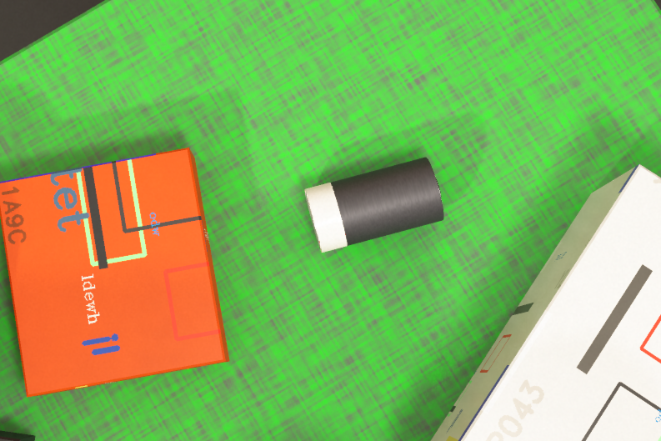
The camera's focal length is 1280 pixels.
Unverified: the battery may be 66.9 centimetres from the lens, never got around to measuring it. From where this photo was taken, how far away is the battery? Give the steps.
True span ~ 5.0 cm
Endpoints: (312, 221), (438, 187)
Span in the image = sqrt((438 - 312)**2 + (221 - 187)**2) = 131 px
Distance = focal length * true span / span in the image = 1280 * 5.0 / 131 = 48.9 cm
